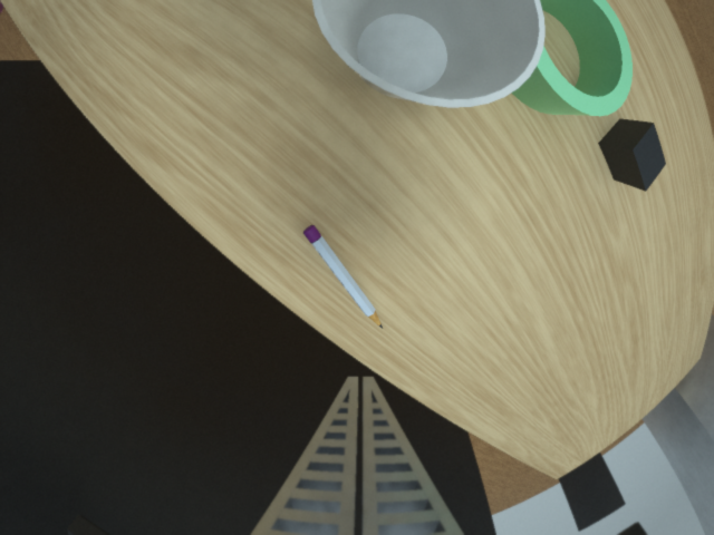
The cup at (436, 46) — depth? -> Depth: 14.1 centimetres.
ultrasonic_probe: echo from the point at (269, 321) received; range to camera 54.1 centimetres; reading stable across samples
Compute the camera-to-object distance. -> That's 54.1 centimetres.
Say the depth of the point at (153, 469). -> It's 20 centimetres away.
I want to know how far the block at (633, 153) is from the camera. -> The depth is 13.1 centimetres.
